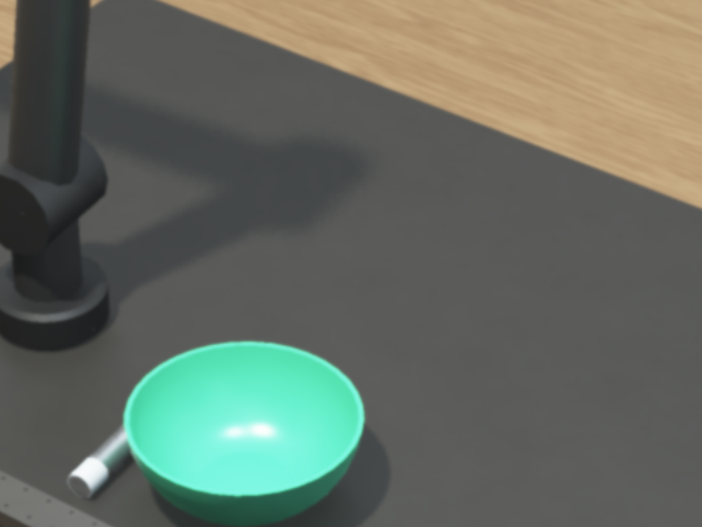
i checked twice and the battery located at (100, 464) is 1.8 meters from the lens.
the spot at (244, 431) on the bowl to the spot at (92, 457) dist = 0.1 meters.
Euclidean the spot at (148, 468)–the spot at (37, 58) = 0.3 meters.
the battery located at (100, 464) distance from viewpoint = 1.8 meters.
